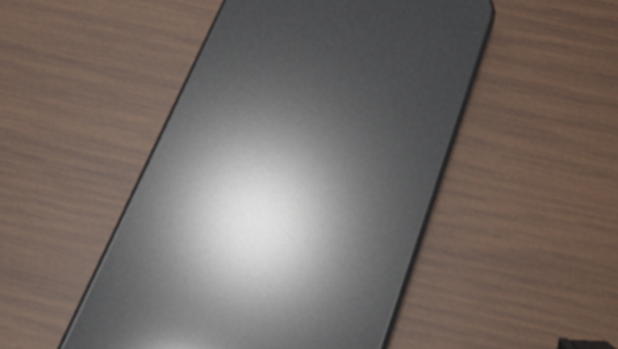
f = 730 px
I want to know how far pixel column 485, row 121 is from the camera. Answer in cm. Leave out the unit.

20.6

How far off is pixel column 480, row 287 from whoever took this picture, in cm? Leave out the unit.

18.9

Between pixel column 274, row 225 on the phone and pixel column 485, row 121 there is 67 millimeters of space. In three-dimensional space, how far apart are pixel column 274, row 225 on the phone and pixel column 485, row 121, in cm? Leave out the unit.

6.7

